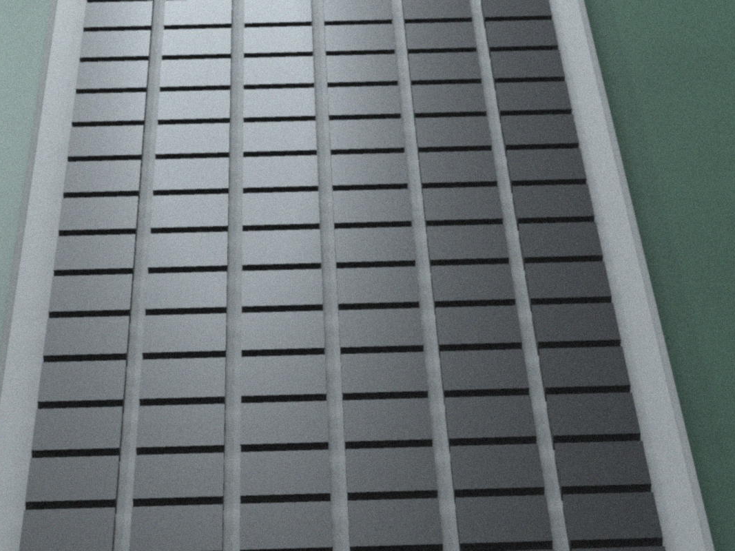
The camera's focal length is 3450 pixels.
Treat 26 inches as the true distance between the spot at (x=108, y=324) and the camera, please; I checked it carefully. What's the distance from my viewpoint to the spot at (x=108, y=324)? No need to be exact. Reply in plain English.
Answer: That's 26 inches.
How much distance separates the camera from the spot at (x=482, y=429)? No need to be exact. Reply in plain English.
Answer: 24 inches.
